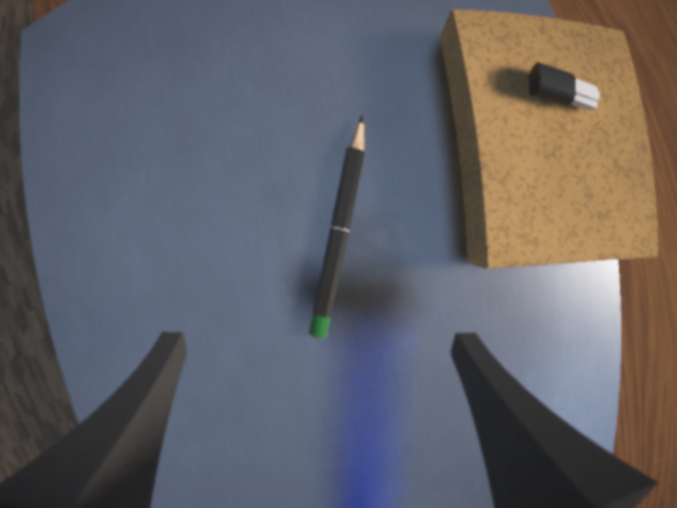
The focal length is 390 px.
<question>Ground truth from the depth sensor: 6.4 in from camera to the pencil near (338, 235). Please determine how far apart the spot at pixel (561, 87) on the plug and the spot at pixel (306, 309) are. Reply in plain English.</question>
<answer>It comes to 5.6 in.</answer>
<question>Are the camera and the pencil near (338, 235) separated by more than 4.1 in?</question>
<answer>yes</answer>
